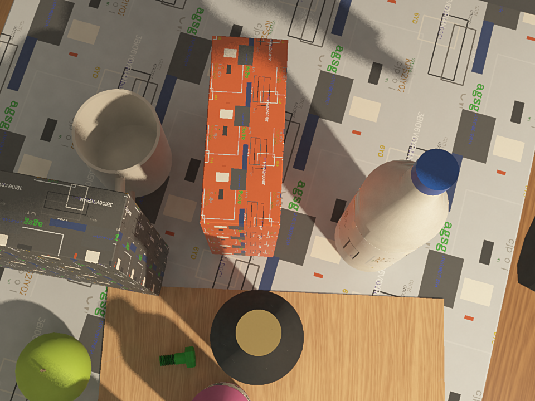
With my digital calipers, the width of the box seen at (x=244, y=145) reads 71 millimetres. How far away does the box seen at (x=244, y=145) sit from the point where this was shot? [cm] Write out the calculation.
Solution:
True span ≈ 7.1 cm, as given
Opposite edges: (205, 144), (283, 148)
Apparent span = √((283 − 205)² + (148 − 144)²) = 78 px
Focal length ≈ 740 px
Depth = focal length × true span ÷ apparent span = 740 × 7.1 ÷ 78 = 67.4 cm
